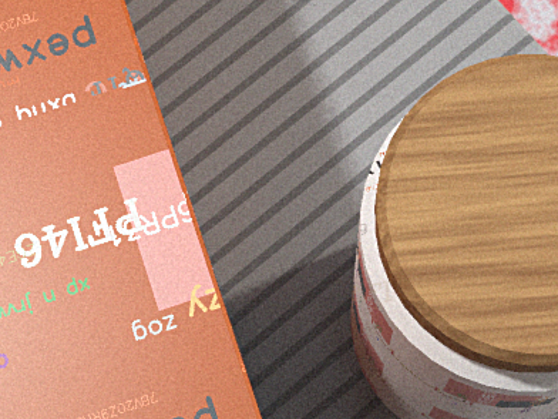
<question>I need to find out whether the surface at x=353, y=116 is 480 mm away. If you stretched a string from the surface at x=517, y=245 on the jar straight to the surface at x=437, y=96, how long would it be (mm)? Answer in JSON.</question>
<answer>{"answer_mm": 35}</answer>
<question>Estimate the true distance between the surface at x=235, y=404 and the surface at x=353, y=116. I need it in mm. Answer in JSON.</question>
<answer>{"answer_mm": 193}</answer>
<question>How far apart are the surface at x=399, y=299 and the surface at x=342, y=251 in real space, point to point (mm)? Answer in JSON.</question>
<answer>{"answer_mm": 136}</answer>
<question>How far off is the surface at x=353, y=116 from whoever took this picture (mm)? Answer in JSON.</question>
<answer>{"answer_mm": 484}</answer>
